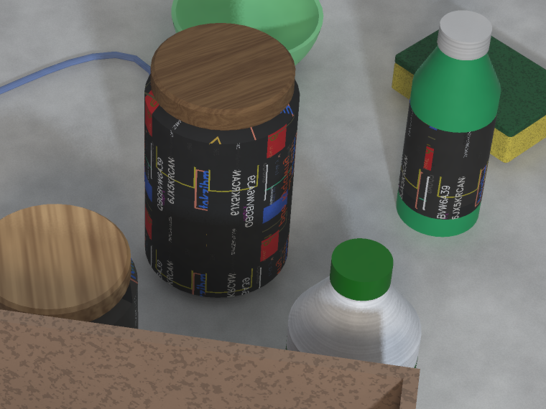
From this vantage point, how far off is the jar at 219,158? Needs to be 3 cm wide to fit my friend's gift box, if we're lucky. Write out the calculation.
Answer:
Actual size ≈ 8.5 cm
Opposite edges: (144, 160), (294, 160)
Size in pixels = 294 - 144 = 150 px
Focal length ≈ 1750 px
Depth = focal length · actual size / size in pixels = 1750 · 8.5 / 150 = 99.2 cm
